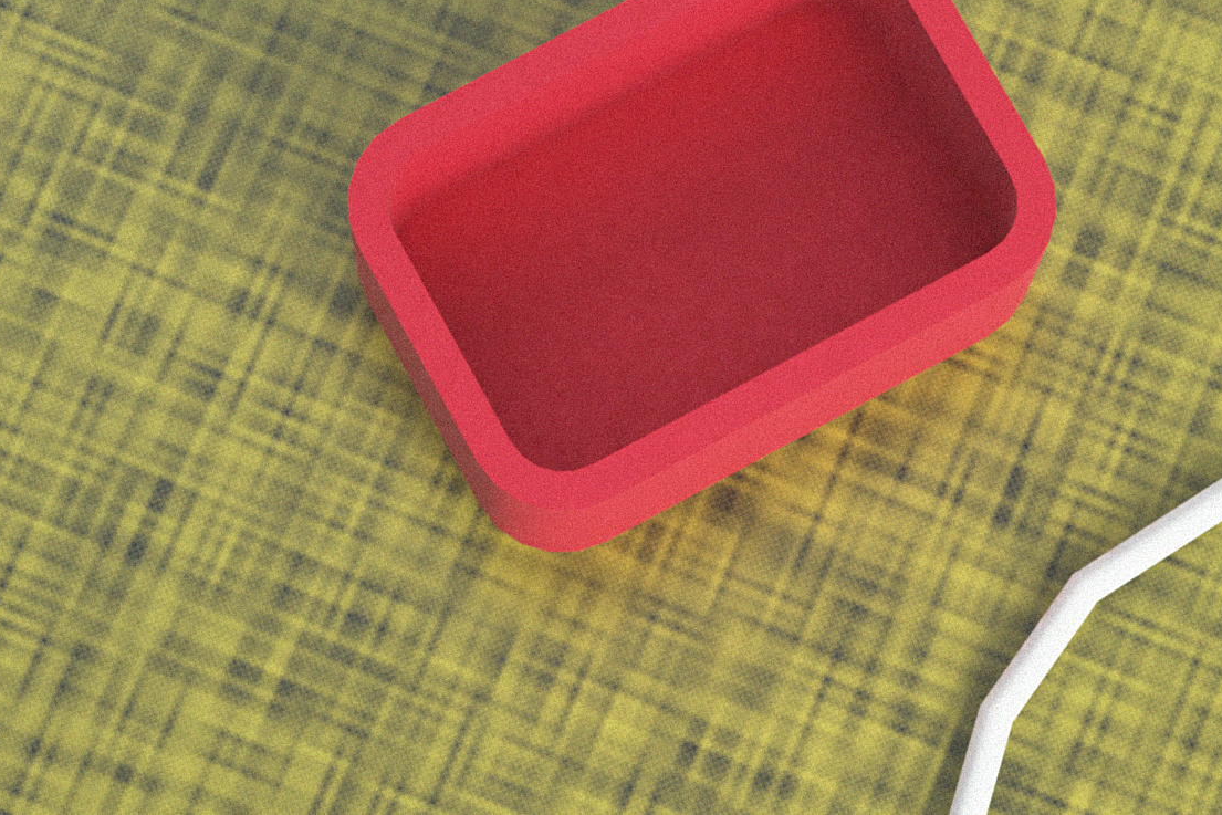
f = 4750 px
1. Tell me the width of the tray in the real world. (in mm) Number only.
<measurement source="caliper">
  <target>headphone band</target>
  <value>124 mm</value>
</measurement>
101
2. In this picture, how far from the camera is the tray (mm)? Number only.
753
